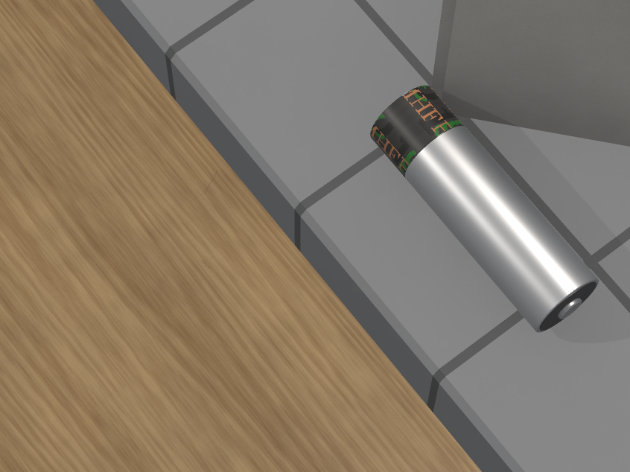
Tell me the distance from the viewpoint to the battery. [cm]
51cm
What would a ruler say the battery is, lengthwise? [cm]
7.2cm
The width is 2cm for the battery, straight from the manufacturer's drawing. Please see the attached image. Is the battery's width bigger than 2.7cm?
No
